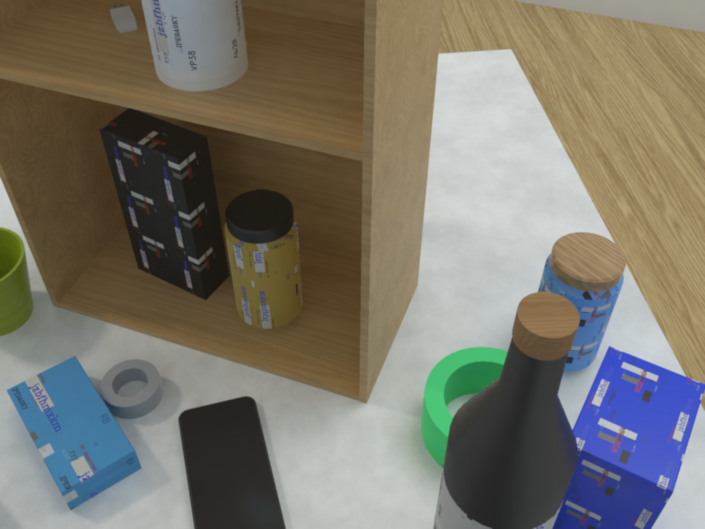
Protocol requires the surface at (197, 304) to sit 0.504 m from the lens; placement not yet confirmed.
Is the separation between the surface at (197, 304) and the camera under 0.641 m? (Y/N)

N

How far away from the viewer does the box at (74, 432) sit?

Approximately 0.639 m

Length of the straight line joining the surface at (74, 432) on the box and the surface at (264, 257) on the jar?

Approximately 0.216 m

